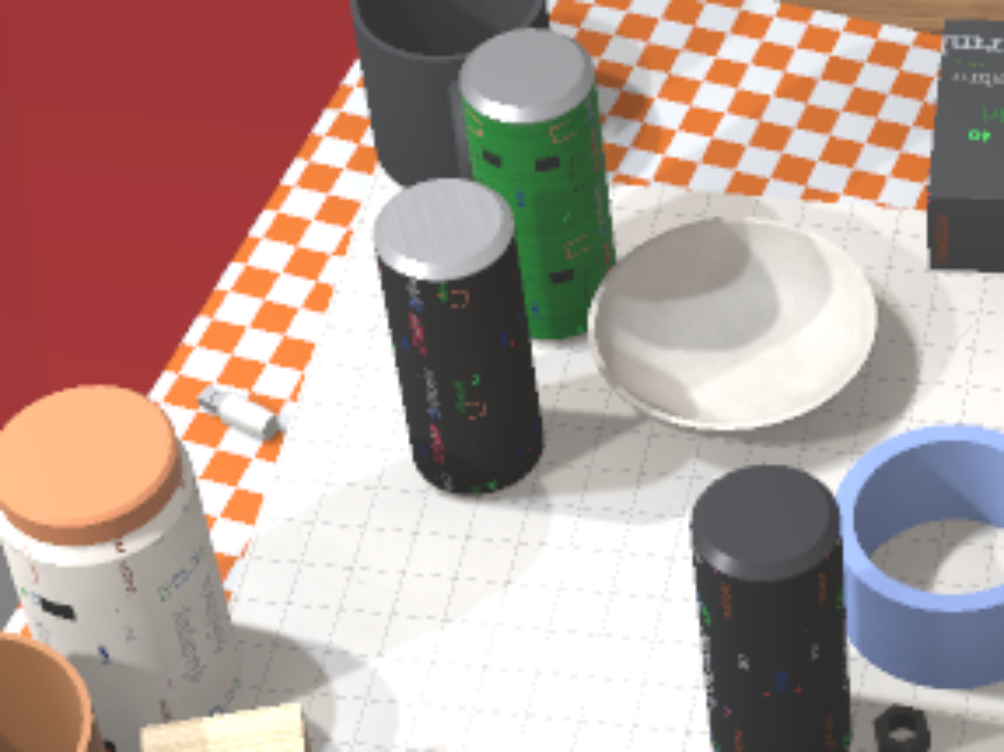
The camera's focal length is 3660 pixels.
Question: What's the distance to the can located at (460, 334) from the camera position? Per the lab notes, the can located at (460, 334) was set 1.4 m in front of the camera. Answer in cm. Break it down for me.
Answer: Distance from the camera ≈ 140.0 cm (as stated)
No estimate is needed, so the answer is 140.0 cm.
